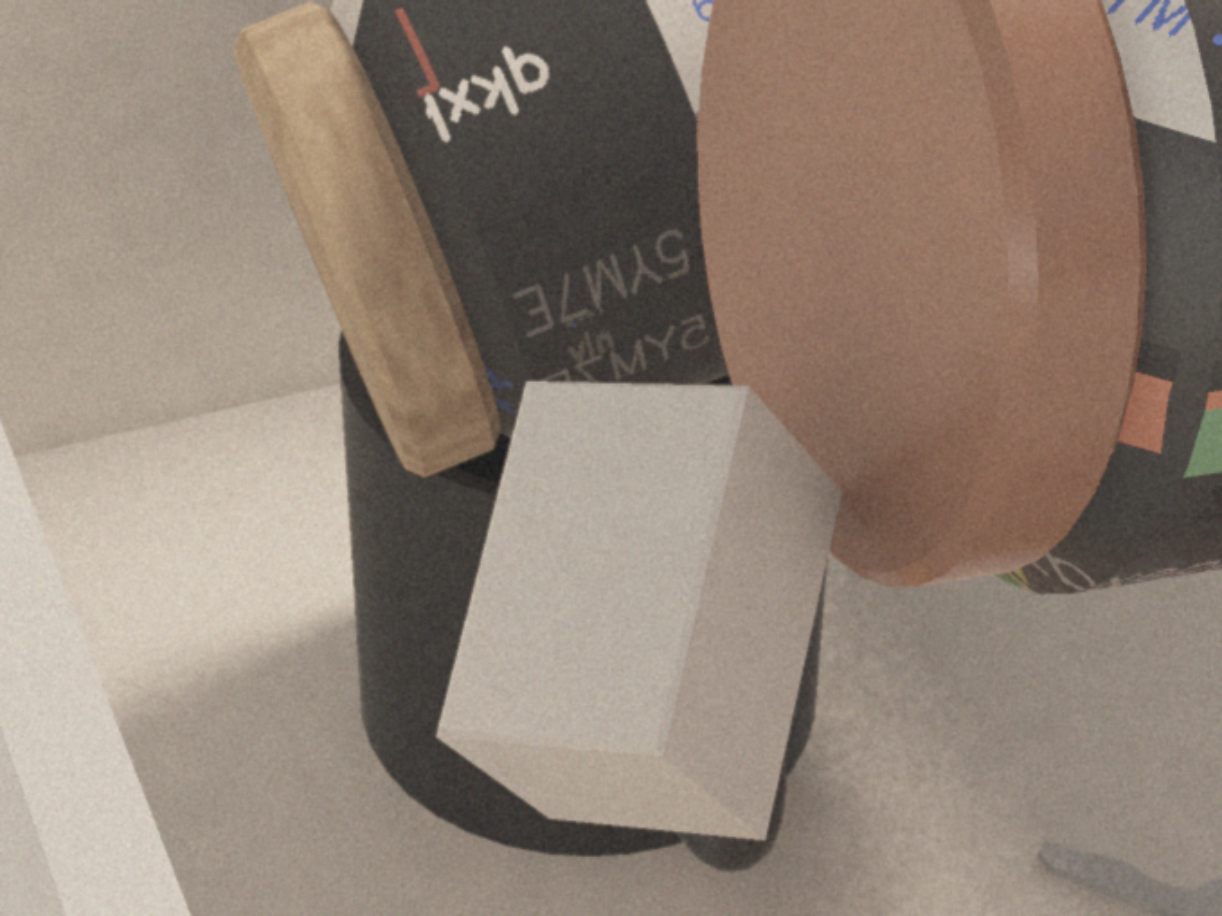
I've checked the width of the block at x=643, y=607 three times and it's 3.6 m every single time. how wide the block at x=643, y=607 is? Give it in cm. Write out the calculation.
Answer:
3.6 m can't be right, so I'll go by the picture.
Distance from the camera ≈ 31.8 cm
Opposite edges: (481, 565), (808, 637)
Size in pixels = √((808 - 481)² + (637 - 565)²) = 335 px
Focal length ≈ 3050 px
Actual size = distance from the camera × size in pixels / focal length = 31.8 × 335 / 3050 = 3.5 cm
